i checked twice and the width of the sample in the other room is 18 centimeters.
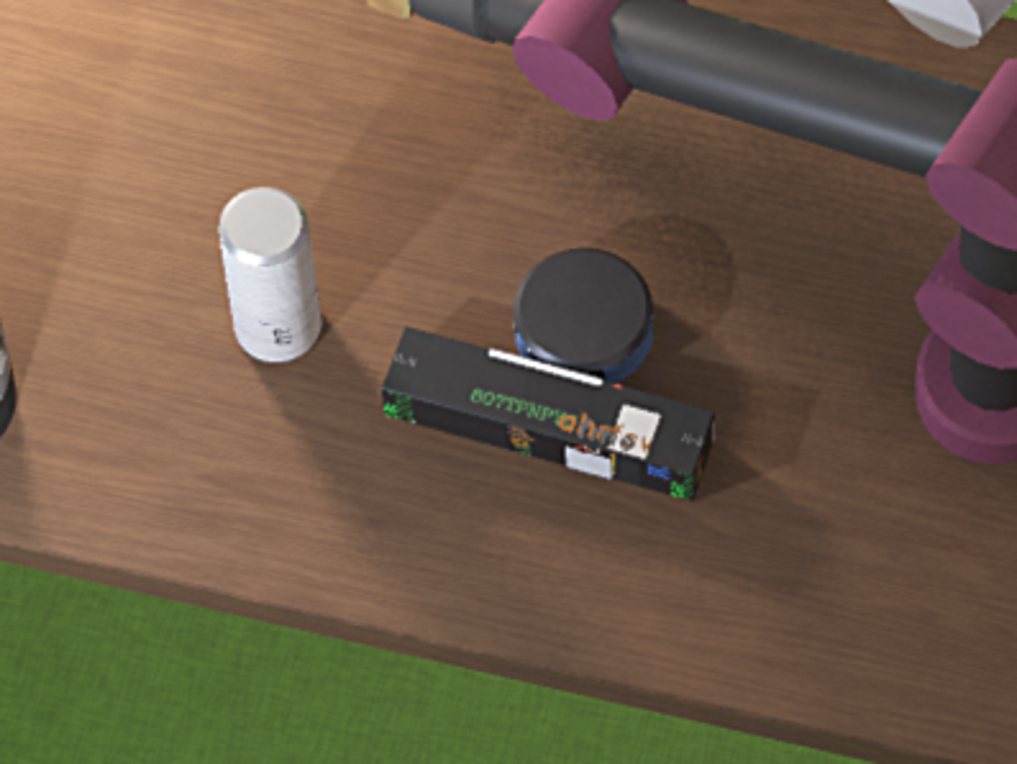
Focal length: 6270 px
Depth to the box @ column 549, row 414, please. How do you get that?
True span ~ 5.4 cm
Edges: (536, 457), (560, 371)
Apparent span = sqrt((560 - 536)**2 + (457 - 371)**2) = 89 px
Depth = focal length * true span / apparent span = 6270 * 5.4 / 89 = 380.4 cm
